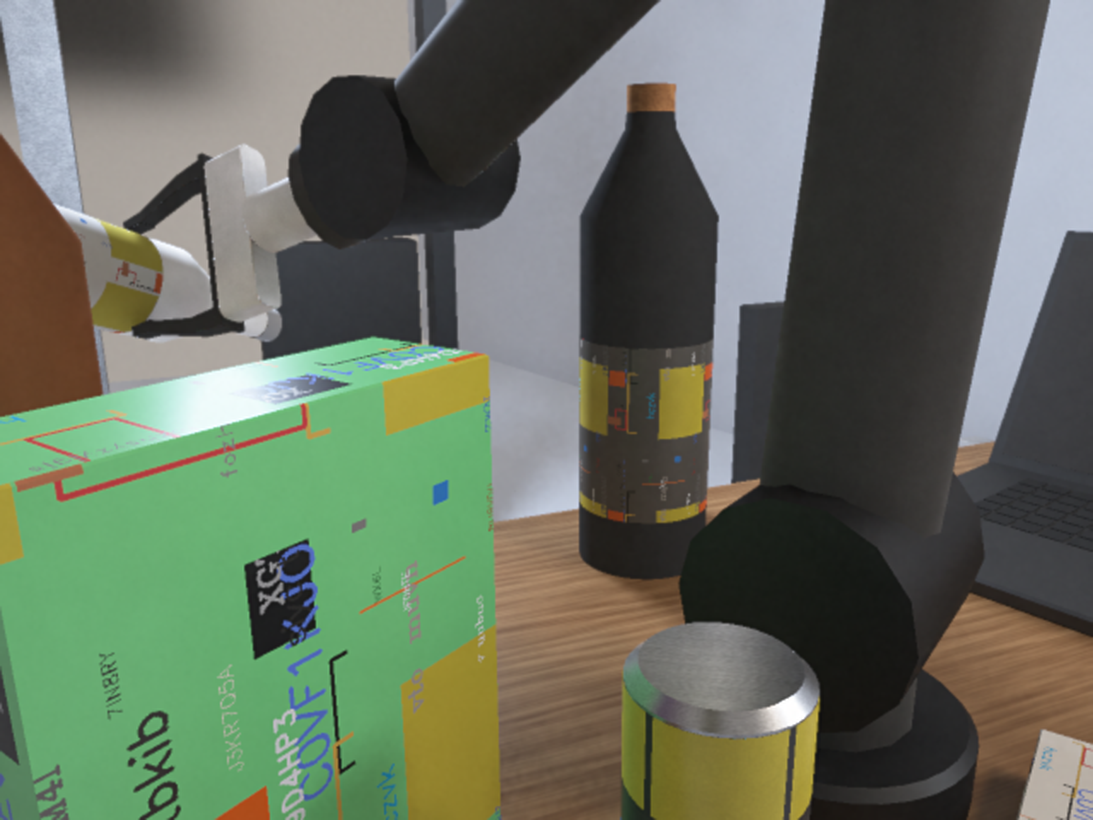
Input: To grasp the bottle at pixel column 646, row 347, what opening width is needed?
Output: 8.4 centimeters
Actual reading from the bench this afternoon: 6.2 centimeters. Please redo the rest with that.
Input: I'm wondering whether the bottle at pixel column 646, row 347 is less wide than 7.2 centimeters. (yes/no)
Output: yes
